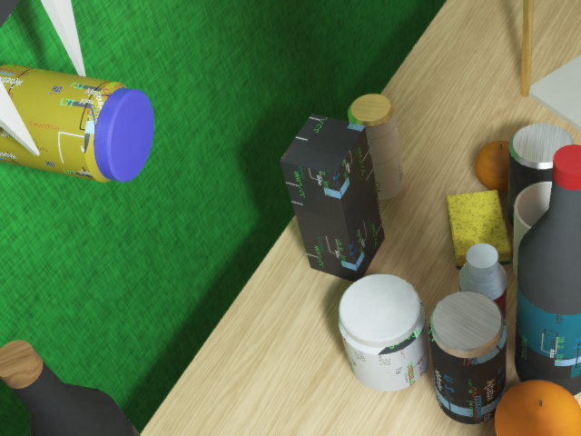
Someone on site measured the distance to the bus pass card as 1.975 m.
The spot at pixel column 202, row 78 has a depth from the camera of 1.169 m.
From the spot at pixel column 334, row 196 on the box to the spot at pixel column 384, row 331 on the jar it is 0.146 m.
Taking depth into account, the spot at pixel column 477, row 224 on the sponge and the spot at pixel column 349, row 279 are 0.157 m apart.
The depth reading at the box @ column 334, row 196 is 0.827 m.
